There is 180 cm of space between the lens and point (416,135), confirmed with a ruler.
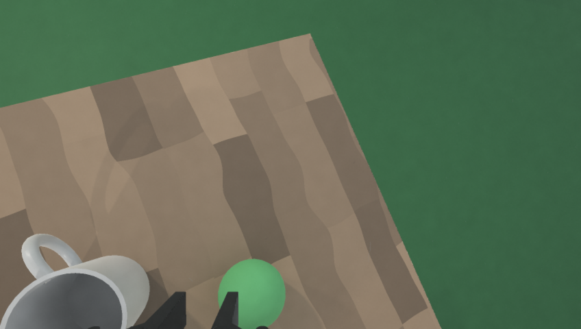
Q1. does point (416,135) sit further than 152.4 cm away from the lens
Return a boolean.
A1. true

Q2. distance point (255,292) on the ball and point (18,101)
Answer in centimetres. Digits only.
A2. 145.8

